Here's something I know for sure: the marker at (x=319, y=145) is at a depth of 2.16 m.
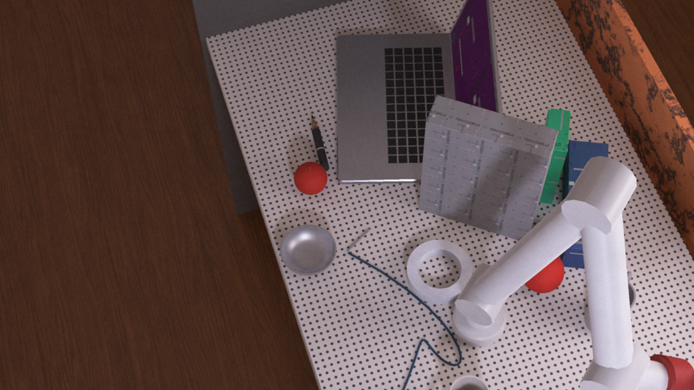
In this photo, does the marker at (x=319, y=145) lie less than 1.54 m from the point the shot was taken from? no
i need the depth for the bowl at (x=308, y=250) 2.06 m
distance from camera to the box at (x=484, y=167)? 1.9 m
